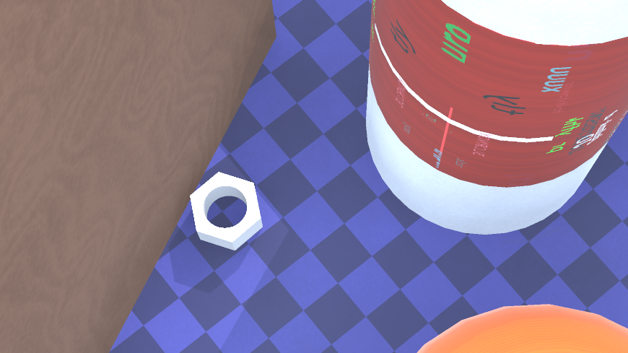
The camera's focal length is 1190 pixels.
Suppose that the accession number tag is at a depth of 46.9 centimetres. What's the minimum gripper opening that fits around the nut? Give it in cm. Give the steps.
Depth ~ 29.3 cm
Endpoints: (194, 217), (258, 204)
Span in pixels = sqrt((258 - 194)**2 + (217 - 204)**2) = 65 px
Real span = depth * span in pixels / focal length = 29.3 * 65 / 1190 = 1.6 cm
